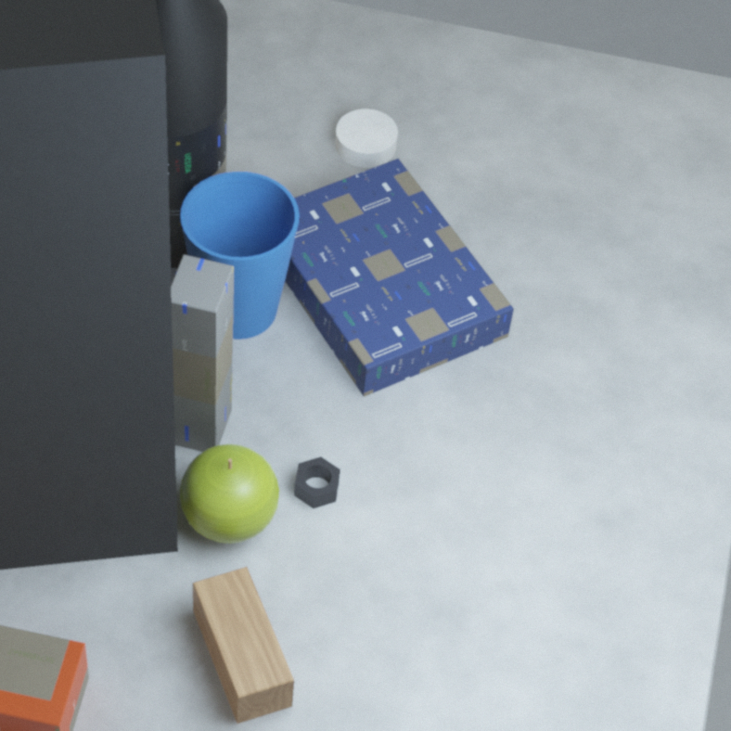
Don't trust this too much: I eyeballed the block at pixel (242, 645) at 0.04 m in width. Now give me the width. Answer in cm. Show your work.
Depth ≈ 130.4 cm
Edges: (211, 656), (274, 632)
Apparent span = √((274 - 211)² + (656 - 632)²) = 67 px
Focal length ≈ 1890 px
True span = depth × apparent span / focal length = 130.4 × 67 / 1890 = 4.6 cm
